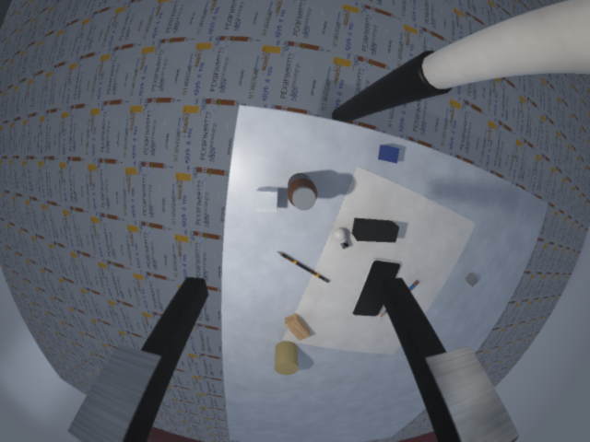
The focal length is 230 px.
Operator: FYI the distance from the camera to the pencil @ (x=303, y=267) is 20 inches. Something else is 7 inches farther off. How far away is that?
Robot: 27 inches
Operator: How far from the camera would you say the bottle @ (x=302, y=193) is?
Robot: 13.4 inches
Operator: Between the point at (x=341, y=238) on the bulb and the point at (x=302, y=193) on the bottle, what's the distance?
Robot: 6.7 inches
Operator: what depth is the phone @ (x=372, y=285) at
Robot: 20.9 inches
